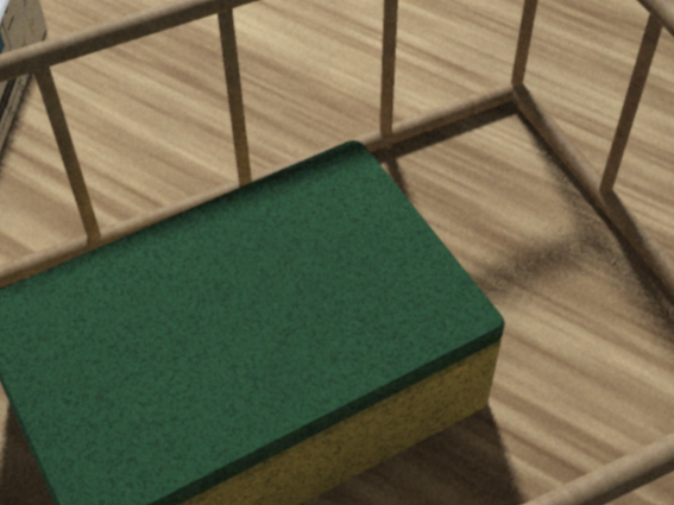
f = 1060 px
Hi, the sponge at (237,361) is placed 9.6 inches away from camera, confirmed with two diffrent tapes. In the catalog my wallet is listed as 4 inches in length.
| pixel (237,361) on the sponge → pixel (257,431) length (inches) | 0.8 |
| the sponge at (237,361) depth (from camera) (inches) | 9.6 |
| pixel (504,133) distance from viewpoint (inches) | 13.4 |
